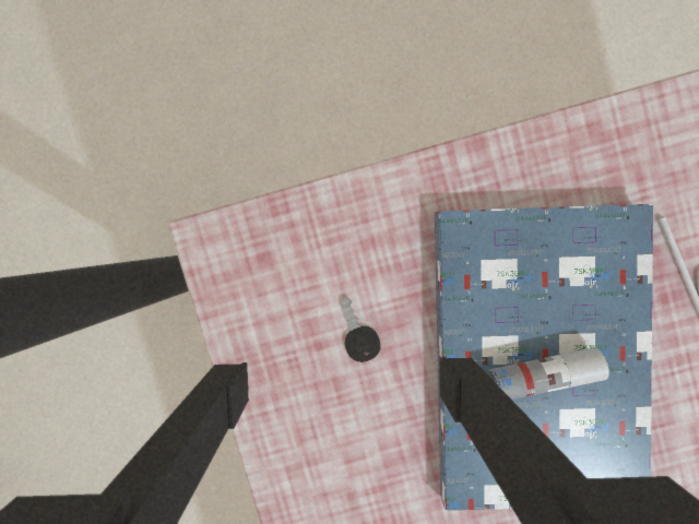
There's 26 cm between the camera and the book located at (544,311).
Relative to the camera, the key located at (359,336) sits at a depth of 27 cm.
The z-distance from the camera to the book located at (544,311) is 26 cm.
